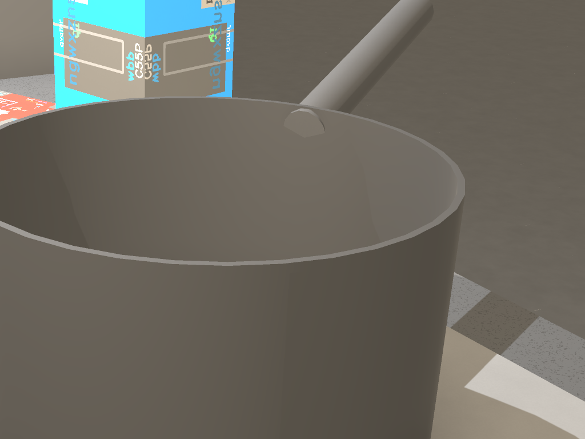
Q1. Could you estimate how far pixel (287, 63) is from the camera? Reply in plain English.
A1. Pixel (287, 63) sits 3996 mm from the camera.

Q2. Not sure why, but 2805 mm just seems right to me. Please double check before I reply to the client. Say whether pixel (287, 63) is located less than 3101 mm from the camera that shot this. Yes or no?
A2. No.

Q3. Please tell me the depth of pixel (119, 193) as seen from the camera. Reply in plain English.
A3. The camera sees pixel (119, 193) at a depth of 529 mm.

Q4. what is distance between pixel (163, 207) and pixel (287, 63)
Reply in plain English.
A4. A string stretched from pixel (163, 207) to pixel (287, 63) would measure 3500 mm.

